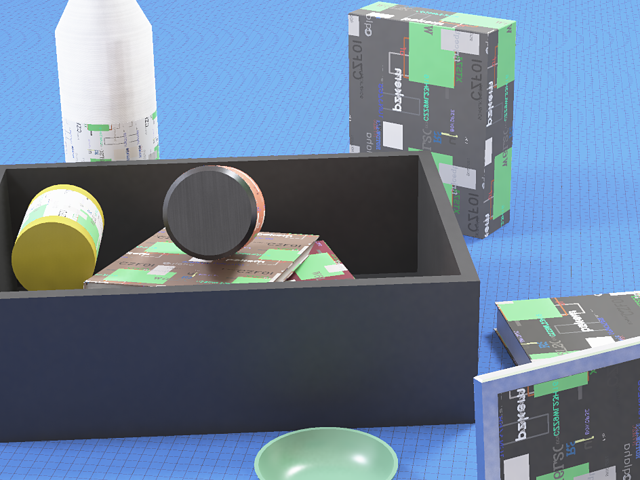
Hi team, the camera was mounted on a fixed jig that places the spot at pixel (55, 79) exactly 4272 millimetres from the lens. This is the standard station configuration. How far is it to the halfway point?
2136 millimetres

